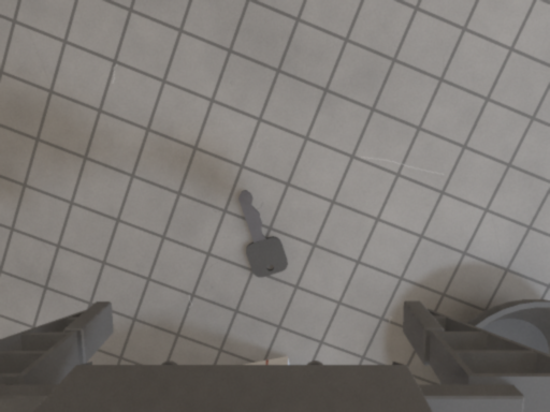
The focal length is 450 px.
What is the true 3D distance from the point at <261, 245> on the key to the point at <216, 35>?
~11.3 centimeters
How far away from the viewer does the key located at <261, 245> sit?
About 25.3 centimeters from the camera.
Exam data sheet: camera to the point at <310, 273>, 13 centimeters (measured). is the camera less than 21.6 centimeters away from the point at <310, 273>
Yes
